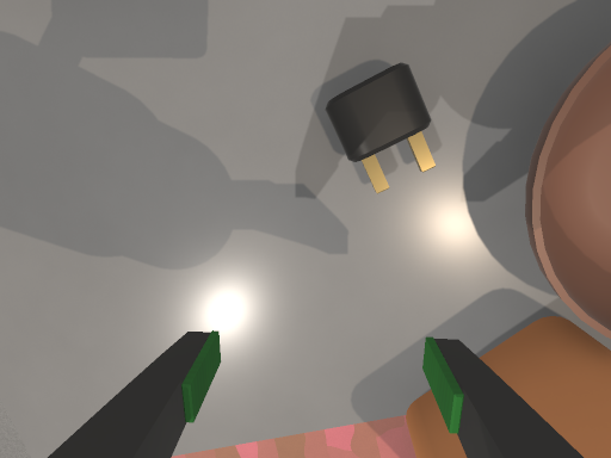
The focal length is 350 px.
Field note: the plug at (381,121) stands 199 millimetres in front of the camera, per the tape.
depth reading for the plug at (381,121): 199 millimetres
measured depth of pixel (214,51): 229 millimetres
